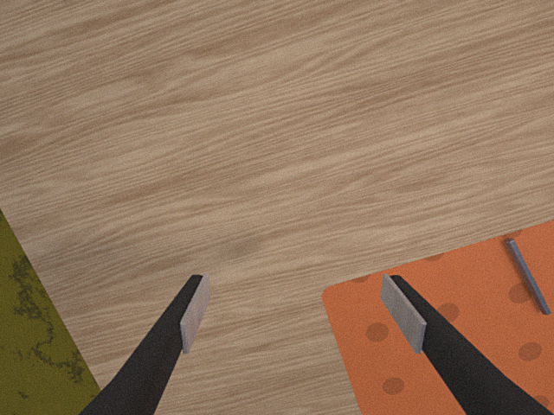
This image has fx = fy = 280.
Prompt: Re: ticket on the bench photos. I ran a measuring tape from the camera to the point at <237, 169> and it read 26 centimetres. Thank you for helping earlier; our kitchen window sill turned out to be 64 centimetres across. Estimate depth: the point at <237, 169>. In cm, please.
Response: 26 centimeters

